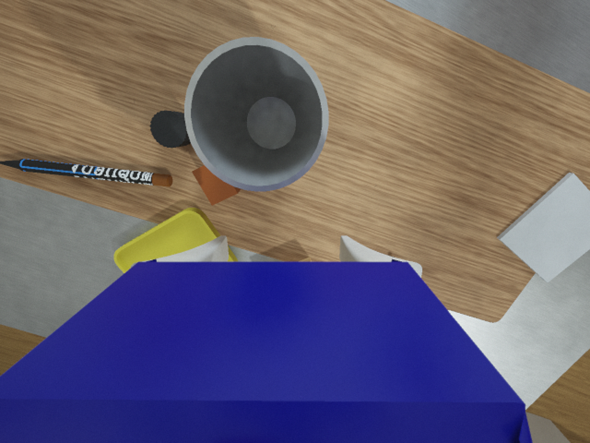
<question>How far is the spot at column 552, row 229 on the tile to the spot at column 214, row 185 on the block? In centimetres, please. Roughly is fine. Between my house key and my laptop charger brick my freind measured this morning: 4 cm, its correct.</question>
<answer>33 cm.</answer>
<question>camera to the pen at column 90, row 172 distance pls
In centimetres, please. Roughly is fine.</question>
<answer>23 cm.</answer>
